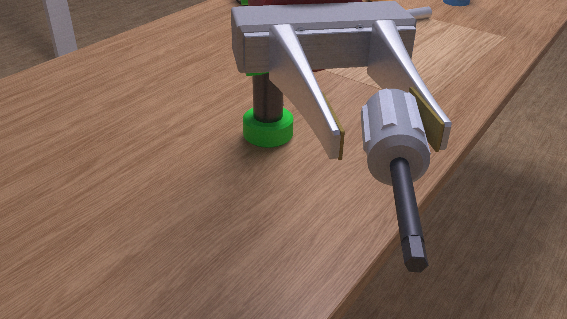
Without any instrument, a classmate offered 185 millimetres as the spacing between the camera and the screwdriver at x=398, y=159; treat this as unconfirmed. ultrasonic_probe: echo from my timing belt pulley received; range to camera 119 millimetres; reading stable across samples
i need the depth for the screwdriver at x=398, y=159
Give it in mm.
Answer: ~208 millimetres
